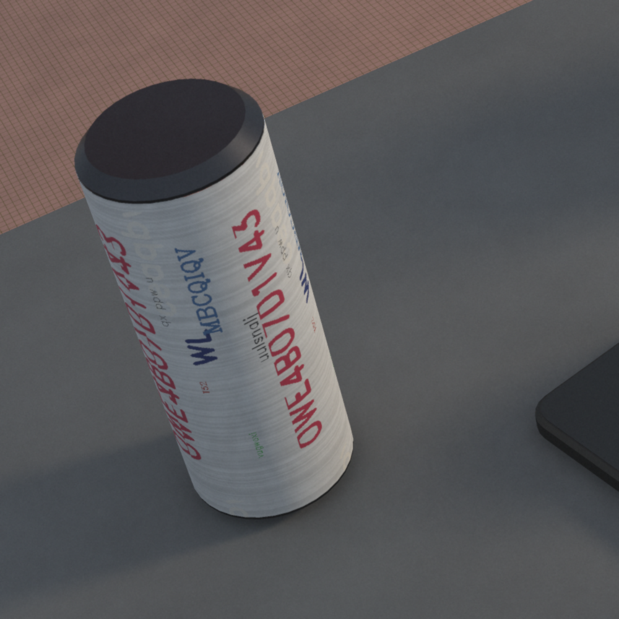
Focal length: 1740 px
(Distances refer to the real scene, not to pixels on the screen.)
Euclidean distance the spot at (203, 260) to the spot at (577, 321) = 161 millimeters.
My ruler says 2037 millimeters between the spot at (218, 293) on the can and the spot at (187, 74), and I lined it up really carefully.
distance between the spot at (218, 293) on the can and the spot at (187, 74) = 2037 millimeters.
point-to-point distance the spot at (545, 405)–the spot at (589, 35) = 216 millimeters.
